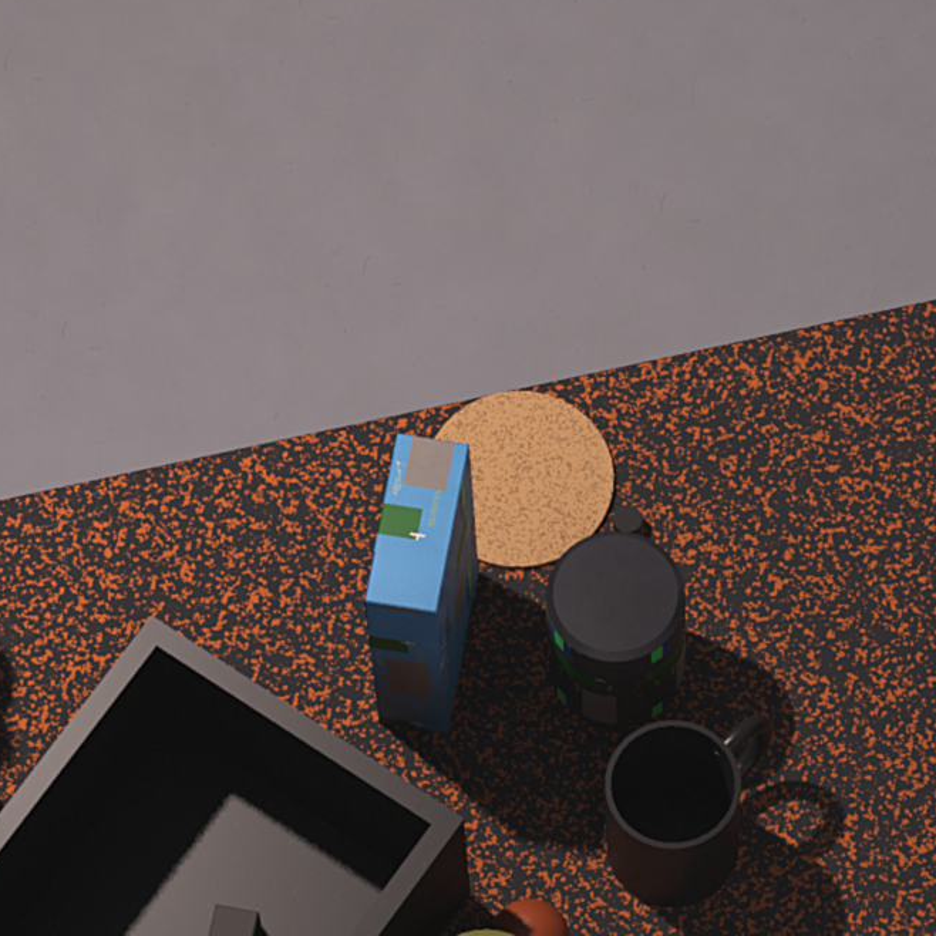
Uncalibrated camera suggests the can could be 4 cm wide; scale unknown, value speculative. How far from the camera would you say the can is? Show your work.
Physical span: about 7.3 cm
Edge pixels: (546, 629), (684, 629)
Span in pixels = 684 - 546 = 138 px
Focal length: about 6220 px
Distance from the camera = focal length * physical span / span in pixels = 6220 * 7.3 / 138 = 329.0 cm
